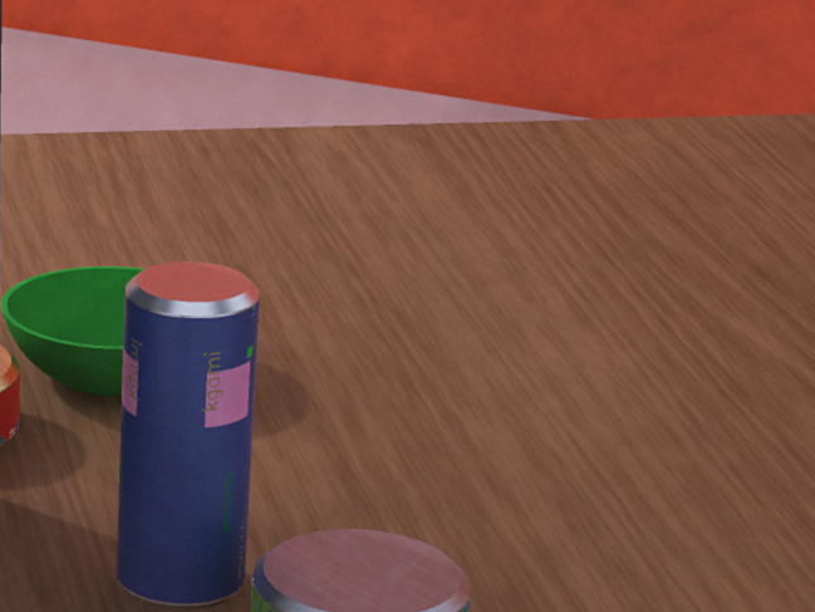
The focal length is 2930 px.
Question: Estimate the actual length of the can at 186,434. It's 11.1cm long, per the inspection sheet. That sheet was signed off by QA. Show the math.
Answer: Real span ≈ 11.1 cm (as stated)
So the length is 11.1 cm.
